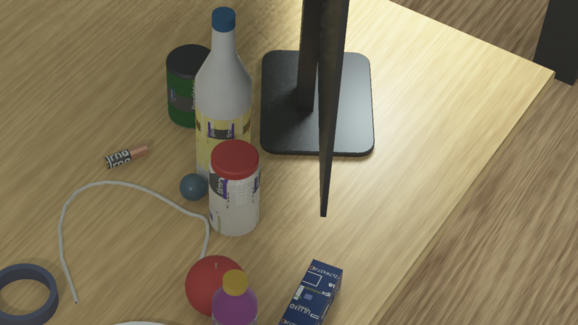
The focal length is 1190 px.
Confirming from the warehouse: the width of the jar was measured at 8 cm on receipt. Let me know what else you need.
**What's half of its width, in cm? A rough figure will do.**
4 cm

